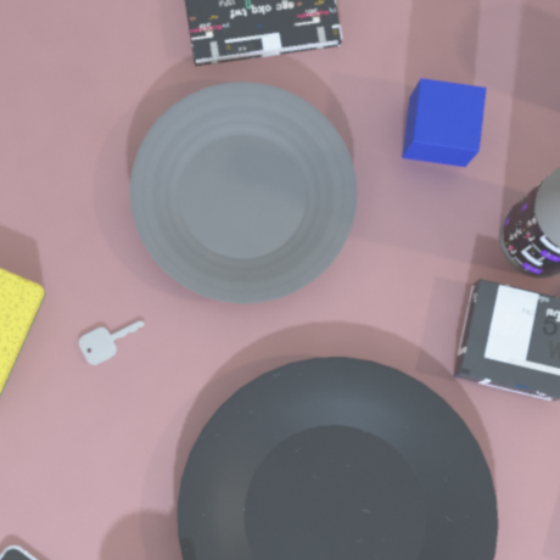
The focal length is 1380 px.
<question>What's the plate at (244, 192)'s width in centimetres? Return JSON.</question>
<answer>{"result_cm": 18.5}</answer>
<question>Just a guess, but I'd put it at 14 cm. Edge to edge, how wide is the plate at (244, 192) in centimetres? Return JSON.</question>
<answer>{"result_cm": 18.5}</answer>
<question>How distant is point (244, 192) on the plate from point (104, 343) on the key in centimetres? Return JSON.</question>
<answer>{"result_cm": 17.1}</answer>
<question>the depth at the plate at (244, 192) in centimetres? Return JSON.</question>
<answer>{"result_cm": 114.4}</answer>
